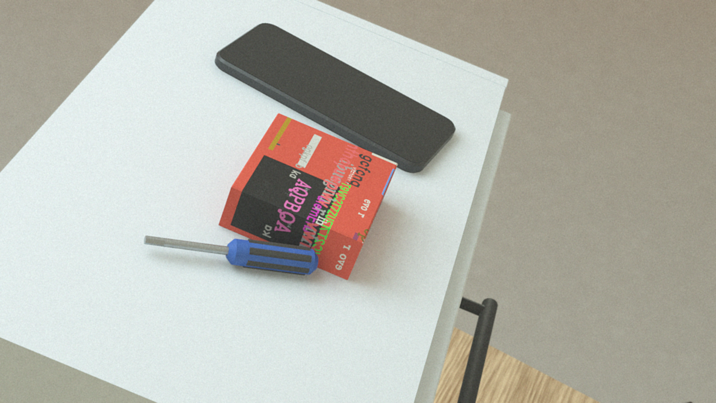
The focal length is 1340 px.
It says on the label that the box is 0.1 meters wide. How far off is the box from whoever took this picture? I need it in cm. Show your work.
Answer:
Real span ≈ 10.0 cm (your figure)
Endpoints: (244, 167), (373, 222)
Span in pixels = √((373 − 244)² + (222 − 167)²) = 140 px
Depth = focal length × real span ÷ span in pixels = 1340 × 10.0 ÷ 140 = 95.7 cm
